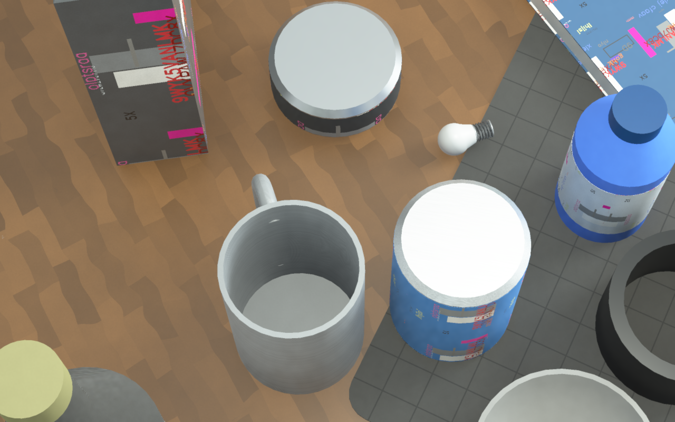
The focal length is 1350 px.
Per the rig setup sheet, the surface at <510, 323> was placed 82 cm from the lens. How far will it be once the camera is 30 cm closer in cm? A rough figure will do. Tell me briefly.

Going by the figure you gave, it's 52 cm.

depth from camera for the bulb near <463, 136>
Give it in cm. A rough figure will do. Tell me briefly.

The bulb near <463, 136> sits 85 cm from the camera.

